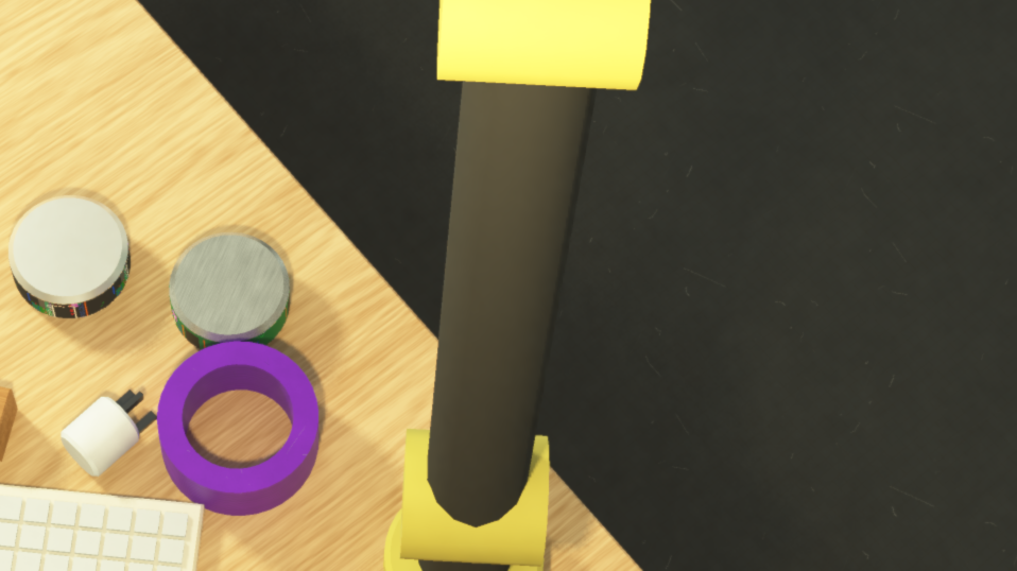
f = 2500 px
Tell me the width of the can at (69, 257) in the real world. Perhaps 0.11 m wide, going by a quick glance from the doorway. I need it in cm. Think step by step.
Depth ≈ 177.0 cm
Opposite edges: (10, 268), (128, 245)
Size in pixels = √((128 − 10)² + (268 − 245)²) = 120 px
True size = depth × size in pixels / focal length = 177.0 × 120 / 2500 = 8.5 cm
